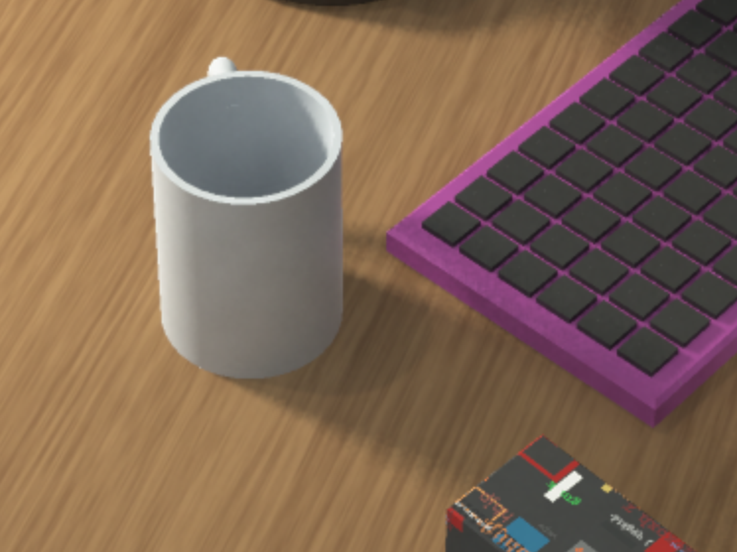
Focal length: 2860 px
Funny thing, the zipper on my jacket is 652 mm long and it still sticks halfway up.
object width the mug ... 67 mm
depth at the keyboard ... 1123 mm
